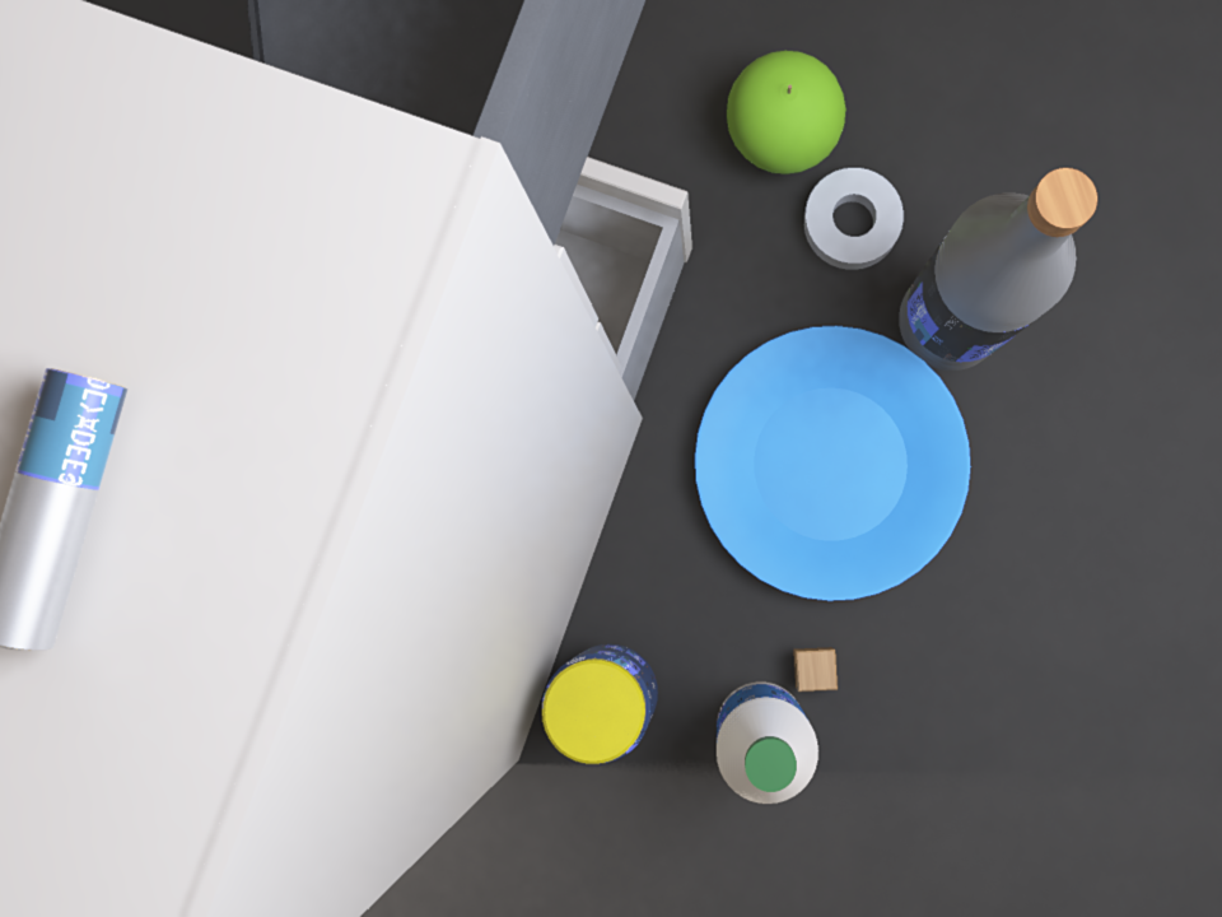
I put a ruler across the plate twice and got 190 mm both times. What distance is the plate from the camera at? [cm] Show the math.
Real span = 19.0 cm, as given
Endpoints: (696, 462), (969, 462)
Span in the image = 969 - 696 = 273 px
Focal length: about 1230 px
Depth = focal length * real span / span in the image = 1230 * 19.0 / 273 = 85.6 cm
